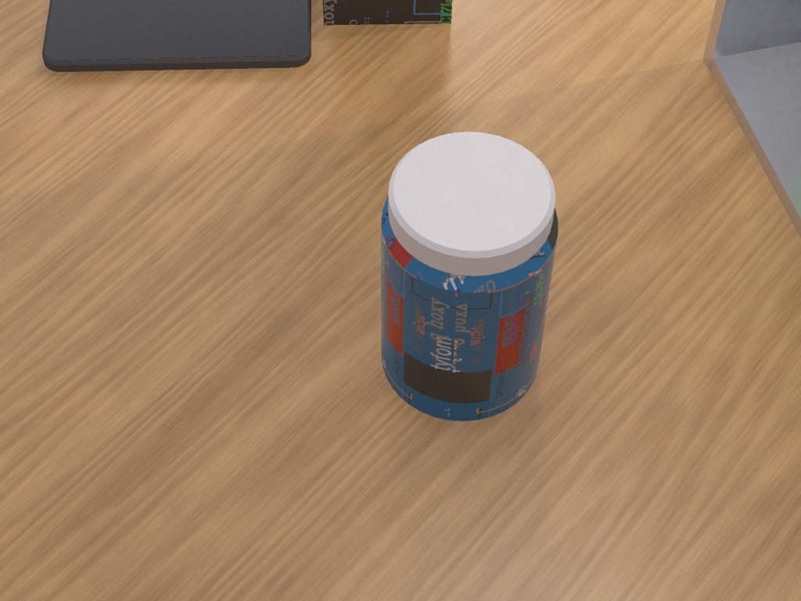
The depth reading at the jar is 58.1 cm.
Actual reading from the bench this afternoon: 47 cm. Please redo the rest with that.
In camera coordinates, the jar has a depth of 47 cm.
